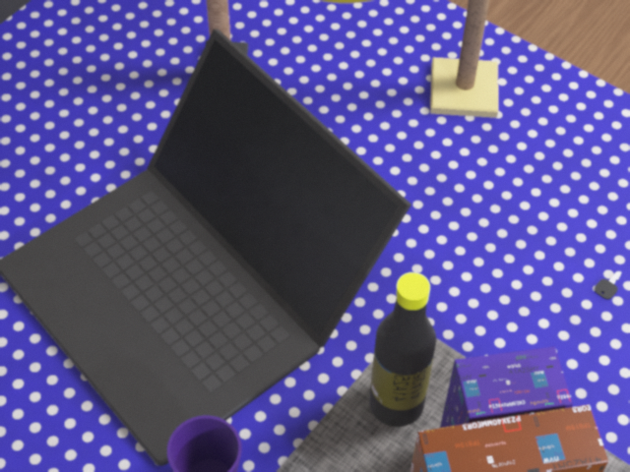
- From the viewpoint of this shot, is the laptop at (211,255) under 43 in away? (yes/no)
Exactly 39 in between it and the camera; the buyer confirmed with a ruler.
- yes
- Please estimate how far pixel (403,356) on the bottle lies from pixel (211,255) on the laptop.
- ~9 in
